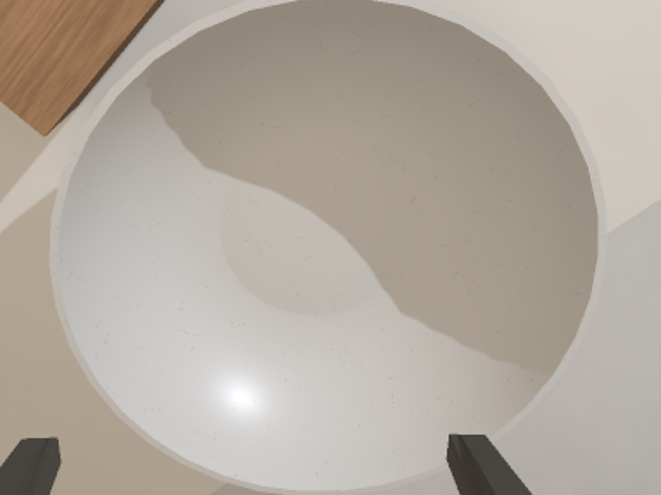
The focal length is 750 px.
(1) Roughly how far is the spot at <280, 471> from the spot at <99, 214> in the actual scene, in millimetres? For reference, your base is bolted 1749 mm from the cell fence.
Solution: 127
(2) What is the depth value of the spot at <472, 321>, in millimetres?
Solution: 314
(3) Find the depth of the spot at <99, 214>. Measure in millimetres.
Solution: 269
